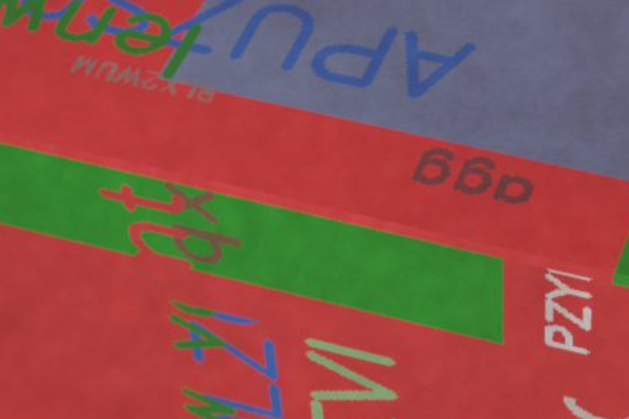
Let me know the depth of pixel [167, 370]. 26.5 centimeters
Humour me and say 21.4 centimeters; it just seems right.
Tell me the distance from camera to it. 26.5 centimeters
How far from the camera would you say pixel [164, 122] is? 24.5 centimeters
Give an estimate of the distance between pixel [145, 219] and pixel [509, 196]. 4.1 centimeters
